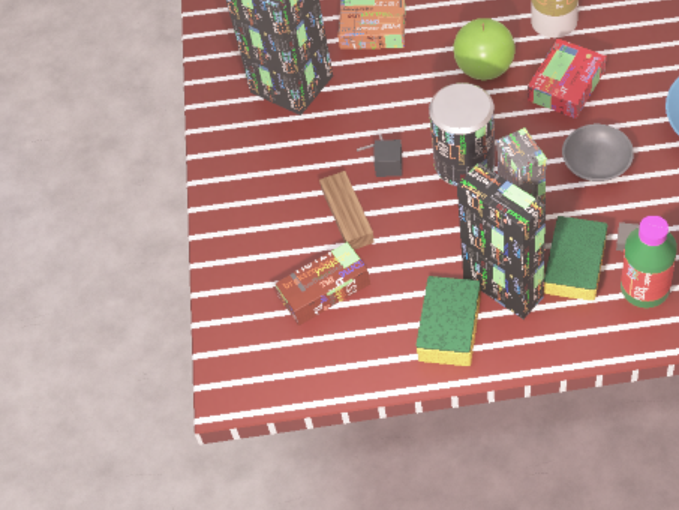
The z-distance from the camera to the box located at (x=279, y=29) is 1.52 m.
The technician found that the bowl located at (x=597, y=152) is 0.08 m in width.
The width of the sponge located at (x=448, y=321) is 0.06 m.
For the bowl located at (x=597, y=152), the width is 0.08 m.
